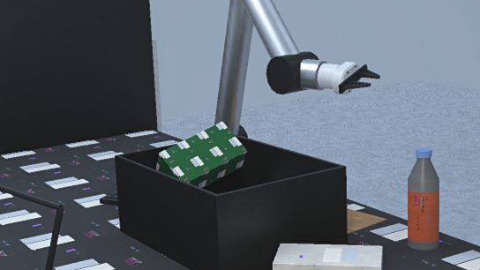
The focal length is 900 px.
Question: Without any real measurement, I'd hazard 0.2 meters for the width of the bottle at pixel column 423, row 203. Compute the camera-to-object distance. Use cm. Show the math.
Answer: Real size: about 5.8 cm
Edge pixels: (408, 198), (438, 198)
Size in pixels = 438 - 408 = 30 px
Distance = focal length * real size / size in pixels = 900 * 5.8 / 30 = 174.0 cm
